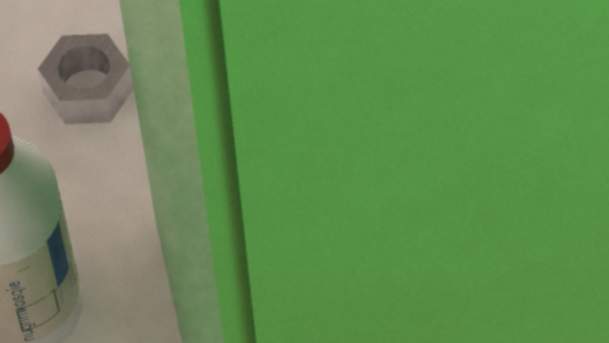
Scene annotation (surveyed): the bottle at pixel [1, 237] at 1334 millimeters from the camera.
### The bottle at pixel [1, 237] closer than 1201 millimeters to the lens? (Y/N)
N

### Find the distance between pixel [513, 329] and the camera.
The depth is 883 millimeters.

